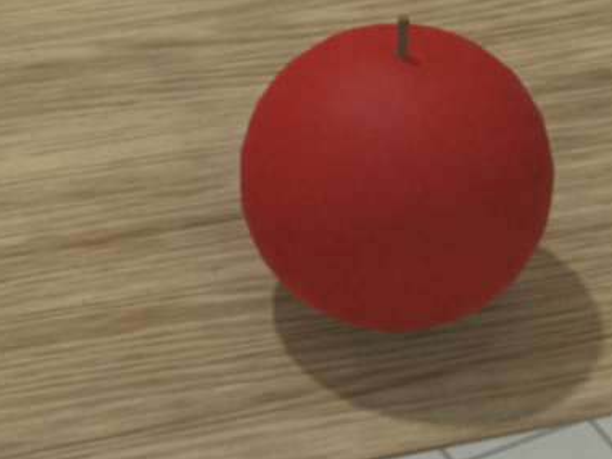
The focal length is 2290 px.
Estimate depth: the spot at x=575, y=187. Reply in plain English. Depth: 0.586 metres.
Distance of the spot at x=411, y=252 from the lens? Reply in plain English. Somewhere near 0.5 metres.
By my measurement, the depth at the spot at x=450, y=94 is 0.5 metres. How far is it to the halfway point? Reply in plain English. That would be 0.25 metres.
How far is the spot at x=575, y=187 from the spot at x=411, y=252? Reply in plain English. I get 0.098 metres.
